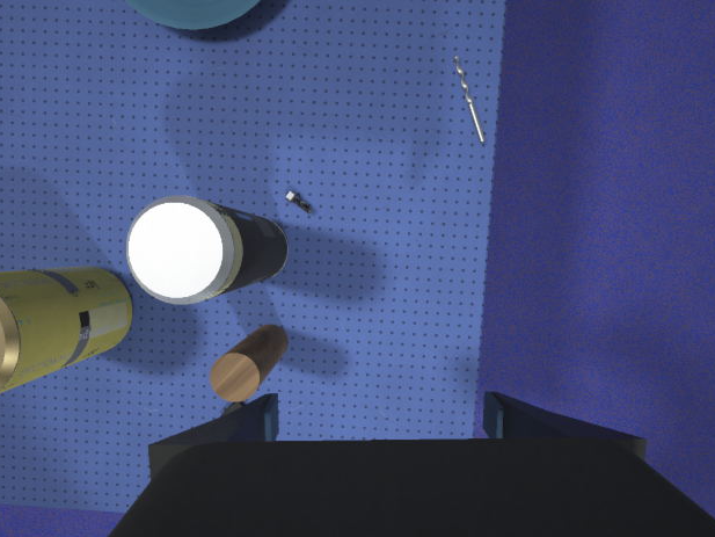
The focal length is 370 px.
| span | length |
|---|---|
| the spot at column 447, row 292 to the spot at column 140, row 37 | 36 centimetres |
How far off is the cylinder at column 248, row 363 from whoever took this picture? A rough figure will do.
~25 centimetres
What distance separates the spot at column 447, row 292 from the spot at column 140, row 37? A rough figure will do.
36 centimetres
